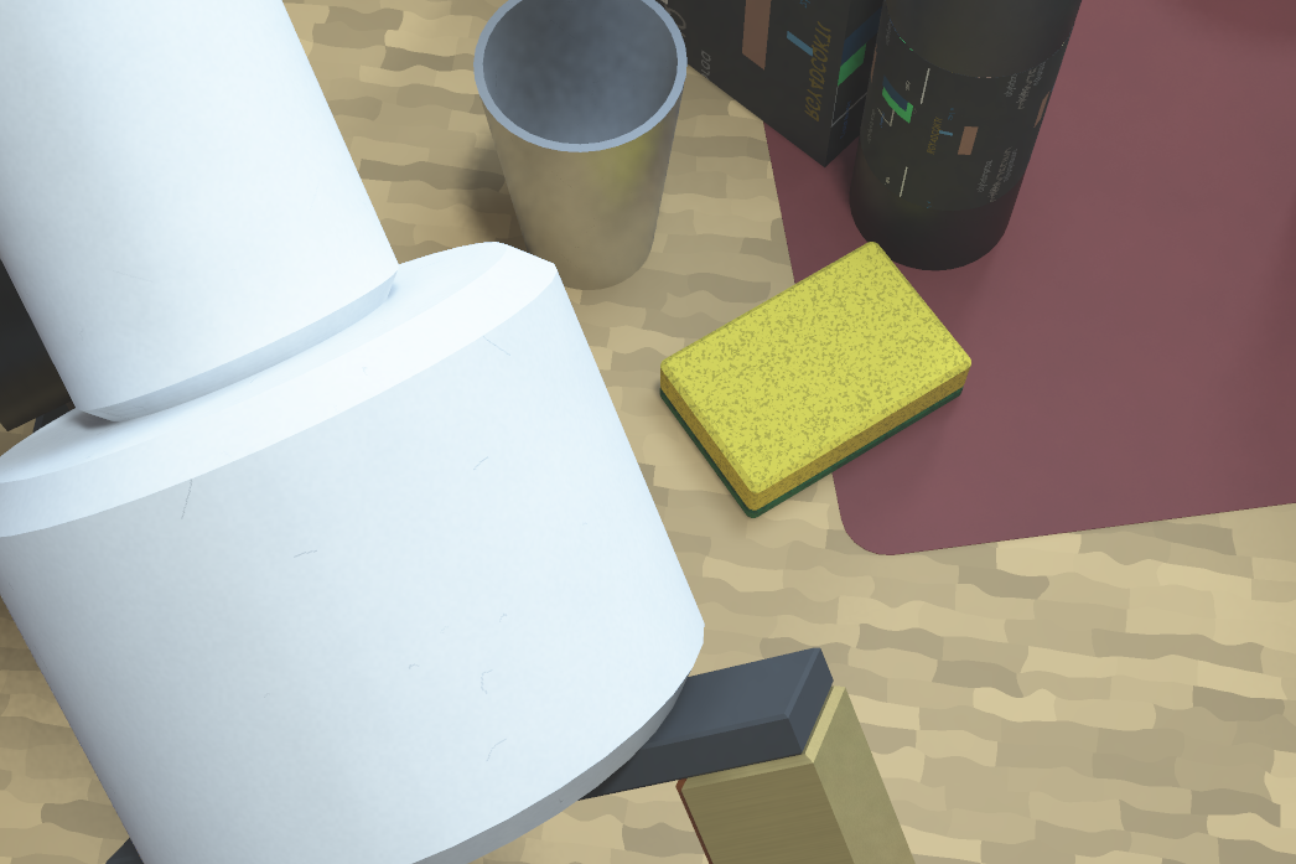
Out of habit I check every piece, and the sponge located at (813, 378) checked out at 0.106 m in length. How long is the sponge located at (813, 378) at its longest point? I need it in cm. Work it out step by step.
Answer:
Actual size ~ 10.6 cm (given)
There's nothing to calculate: the length is 10.6 cm.
